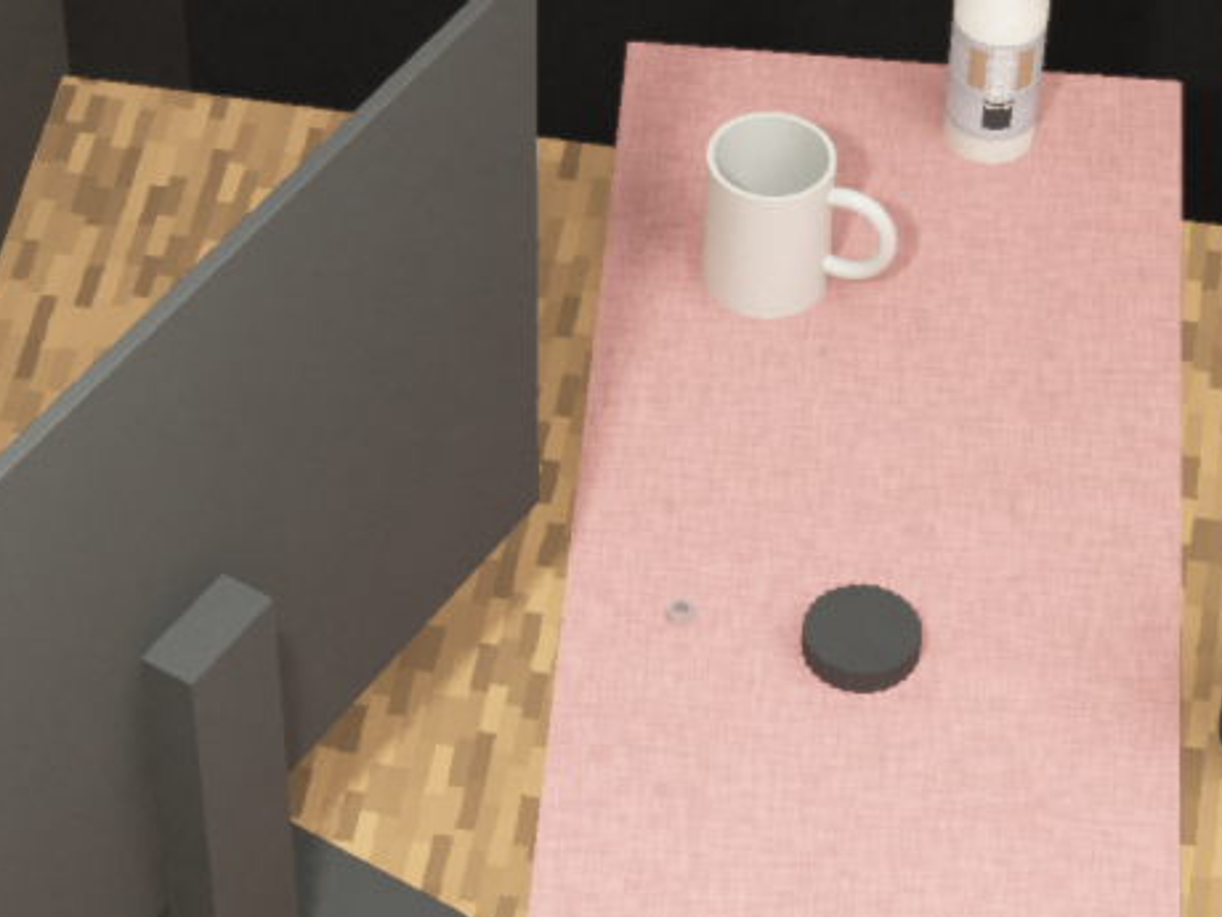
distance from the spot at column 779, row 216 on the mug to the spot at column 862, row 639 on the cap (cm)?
around 24 centimeters
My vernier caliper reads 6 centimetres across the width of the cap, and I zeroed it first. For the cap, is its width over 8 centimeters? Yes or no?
no
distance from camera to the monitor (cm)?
around 187 centimeters
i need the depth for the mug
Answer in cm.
around 234 centimeters
